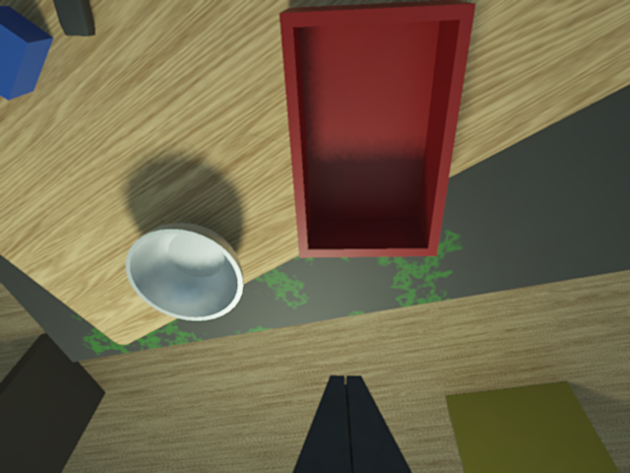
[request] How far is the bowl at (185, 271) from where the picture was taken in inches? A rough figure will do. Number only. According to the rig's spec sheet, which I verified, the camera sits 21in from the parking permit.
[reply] 13
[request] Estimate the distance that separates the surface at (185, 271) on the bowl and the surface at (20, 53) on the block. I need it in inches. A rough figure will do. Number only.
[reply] 7
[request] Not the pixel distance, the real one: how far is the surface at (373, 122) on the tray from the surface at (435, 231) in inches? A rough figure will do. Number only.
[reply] 3
